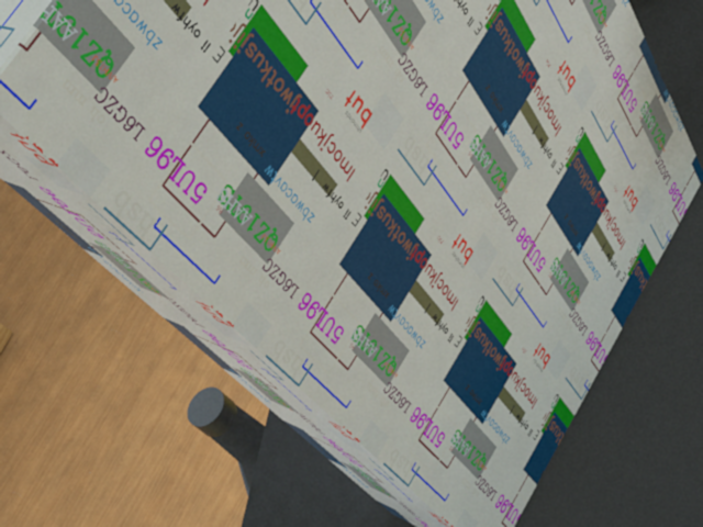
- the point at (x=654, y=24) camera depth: 59.1 centimeters
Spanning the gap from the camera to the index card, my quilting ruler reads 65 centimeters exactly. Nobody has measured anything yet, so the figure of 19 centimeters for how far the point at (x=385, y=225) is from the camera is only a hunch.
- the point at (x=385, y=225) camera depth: 37.3 centimeters
